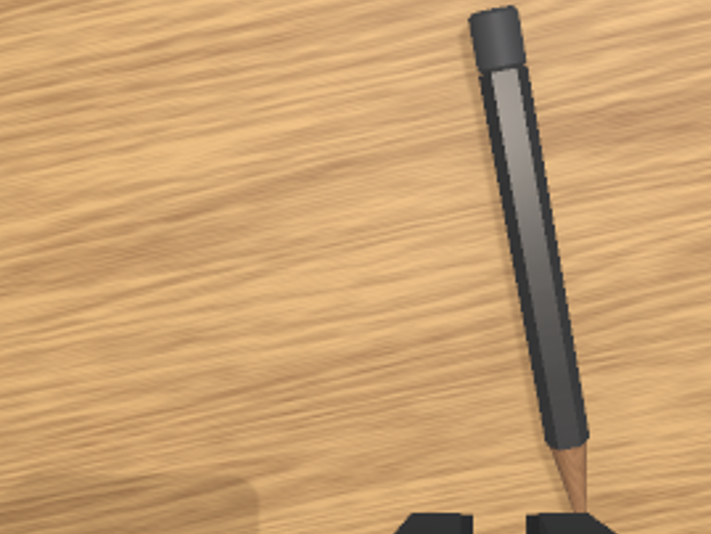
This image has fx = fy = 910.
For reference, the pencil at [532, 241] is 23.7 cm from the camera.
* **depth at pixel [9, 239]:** 26.6 cm
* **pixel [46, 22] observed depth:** 25.2 cm
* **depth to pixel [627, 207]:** 24.4 cm
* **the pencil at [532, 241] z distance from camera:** 23.7 cm
